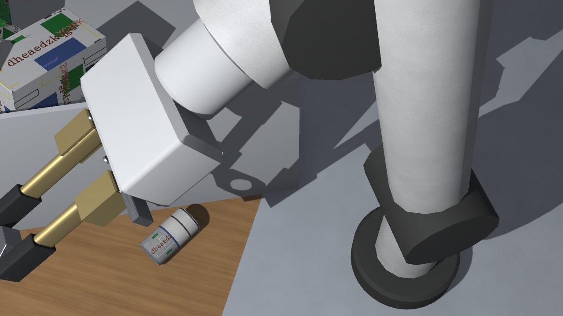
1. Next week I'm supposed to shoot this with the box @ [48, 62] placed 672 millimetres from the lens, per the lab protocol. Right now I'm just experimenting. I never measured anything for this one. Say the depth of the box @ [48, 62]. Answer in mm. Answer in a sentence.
The range from the camera to the box @ [48, 62] is 676 millimetres.
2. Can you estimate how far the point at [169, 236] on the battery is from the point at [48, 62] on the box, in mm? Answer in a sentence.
The point at [48, 62] on the box and the point at [169, 236] on the battery are 225 millimetres apart.
